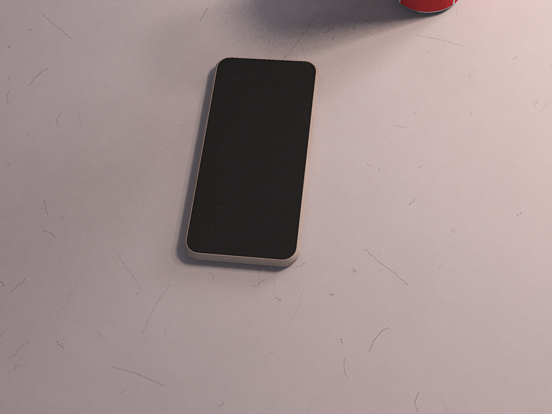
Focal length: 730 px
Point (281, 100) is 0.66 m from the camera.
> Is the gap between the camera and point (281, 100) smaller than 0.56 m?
No
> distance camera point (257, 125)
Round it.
0.65 m
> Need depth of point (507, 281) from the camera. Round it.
0.59 m
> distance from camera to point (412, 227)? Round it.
0.61 m
